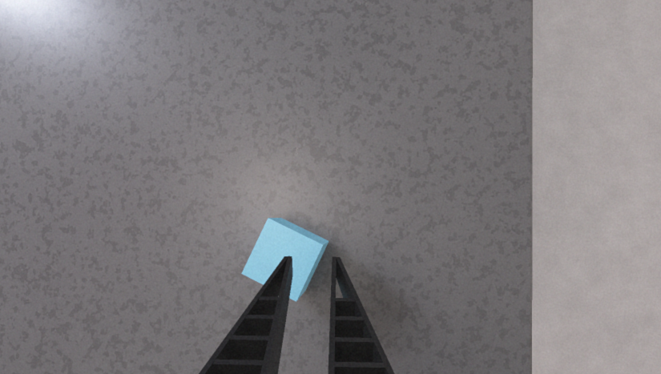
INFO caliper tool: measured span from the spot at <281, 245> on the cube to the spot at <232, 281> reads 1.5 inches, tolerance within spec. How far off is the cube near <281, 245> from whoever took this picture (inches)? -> around 5.9 inches
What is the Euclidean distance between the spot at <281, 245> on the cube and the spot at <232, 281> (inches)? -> 1.5 inches
